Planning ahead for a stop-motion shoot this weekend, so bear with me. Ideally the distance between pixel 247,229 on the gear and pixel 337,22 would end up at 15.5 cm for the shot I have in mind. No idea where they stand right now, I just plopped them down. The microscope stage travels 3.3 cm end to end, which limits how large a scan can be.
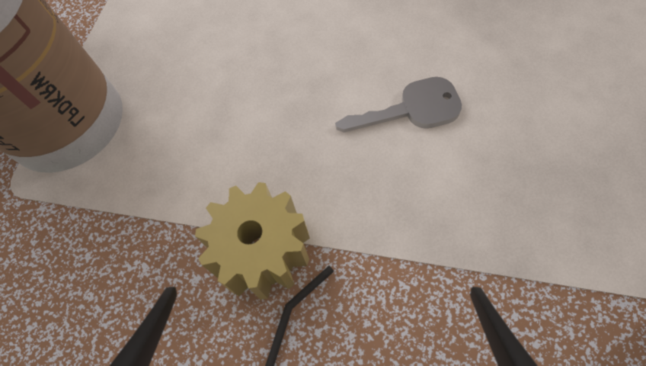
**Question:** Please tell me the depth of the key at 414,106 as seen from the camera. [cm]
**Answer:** 20 cm.

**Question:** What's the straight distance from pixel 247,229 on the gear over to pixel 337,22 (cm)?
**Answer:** 12.5 cm.

